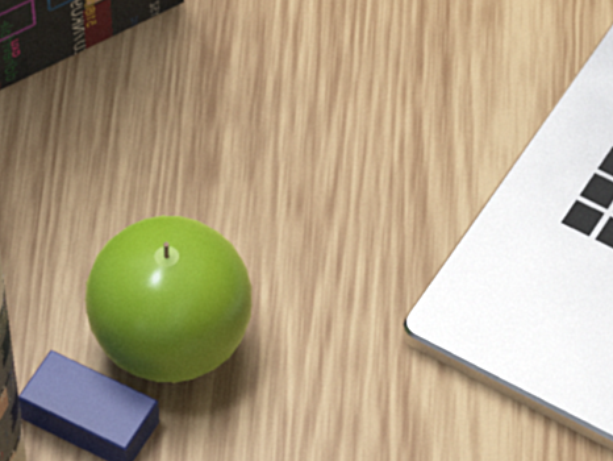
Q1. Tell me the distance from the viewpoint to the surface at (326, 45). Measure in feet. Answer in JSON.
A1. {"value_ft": 5.3}

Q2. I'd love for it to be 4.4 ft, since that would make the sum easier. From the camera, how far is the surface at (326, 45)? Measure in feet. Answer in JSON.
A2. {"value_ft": 5.3}

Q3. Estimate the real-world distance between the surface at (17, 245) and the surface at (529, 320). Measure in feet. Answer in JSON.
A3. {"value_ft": 0.8}

